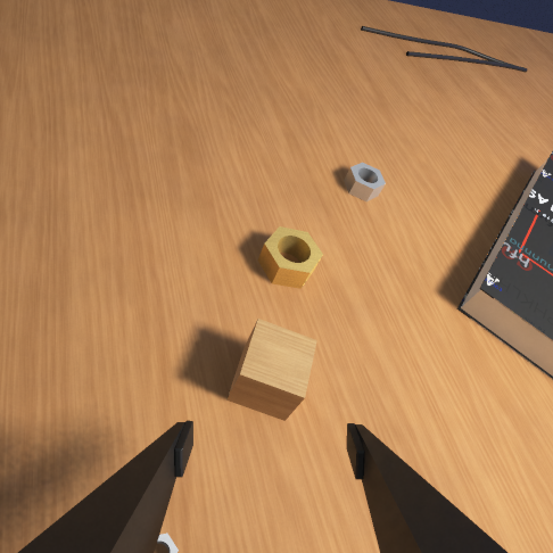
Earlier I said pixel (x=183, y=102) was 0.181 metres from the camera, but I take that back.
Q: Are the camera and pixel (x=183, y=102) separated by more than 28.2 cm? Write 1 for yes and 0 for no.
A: 1
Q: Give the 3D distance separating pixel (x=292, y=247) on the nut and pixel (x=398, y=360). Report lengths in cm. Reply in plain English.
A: A straight line from pixel (x=292, y=247) on the nut to pixel (x=398, y=360) would be 9.3 cm long.
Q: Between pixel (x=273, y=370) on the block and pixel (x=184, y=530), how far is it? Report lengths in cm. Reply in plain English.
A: The vector from pixel (x=273, y=370) on the block to pixel (x=184, y=530) has a length of 7.3 cm.
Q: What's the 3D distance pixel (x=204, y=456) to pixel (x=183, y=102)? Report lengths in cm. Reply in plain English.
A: Going straight from pixel (x=204, y=456) to pixel (x=183, y=102) covers 26.5 cm.
